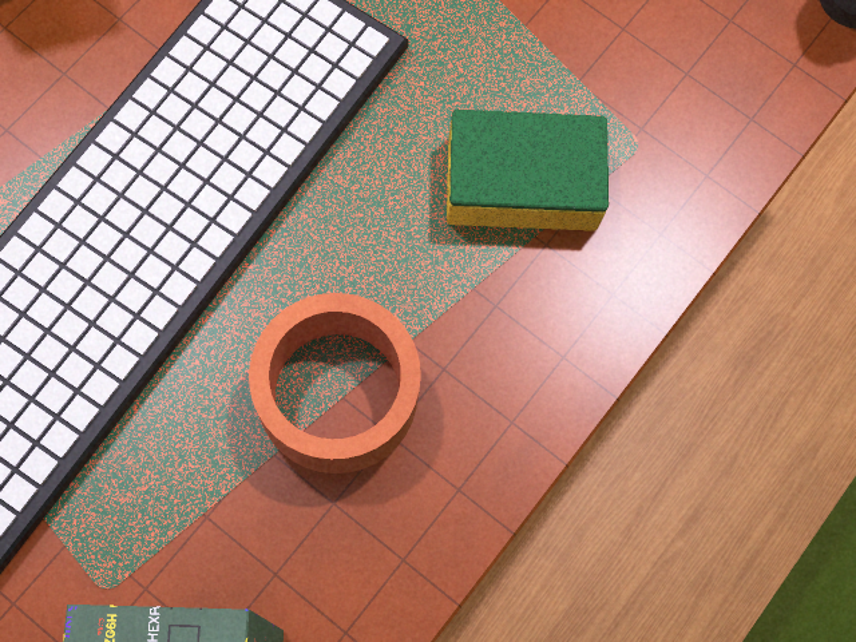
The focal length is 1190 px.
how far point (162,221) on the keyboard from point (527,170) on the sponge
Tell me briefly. Roughly 0.23 m.
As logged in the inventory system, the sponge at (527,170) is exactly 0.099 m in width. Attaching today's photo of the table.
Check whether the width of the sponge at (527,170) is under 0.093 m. No.
